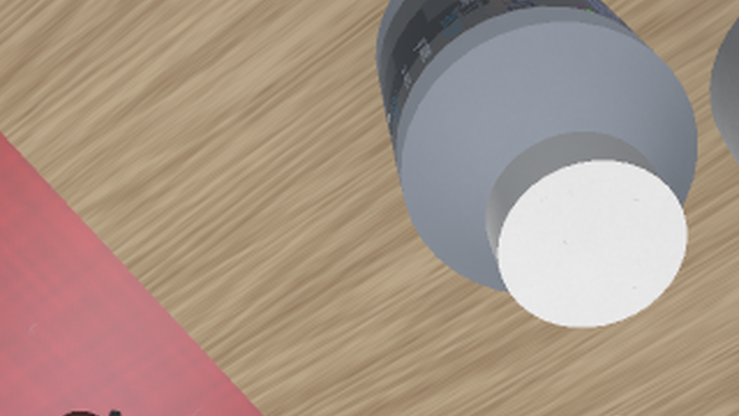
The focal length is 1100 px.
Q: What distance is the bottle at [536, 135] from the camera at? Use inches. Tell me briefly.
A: 7.4 inches or so.
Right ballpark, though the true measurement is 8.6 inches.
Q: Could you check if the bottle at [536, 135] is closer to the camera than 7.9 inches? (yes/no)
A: no
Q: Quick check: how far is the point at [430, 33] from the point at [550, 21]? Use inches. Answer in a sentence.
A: It comes to 1.5 inches.
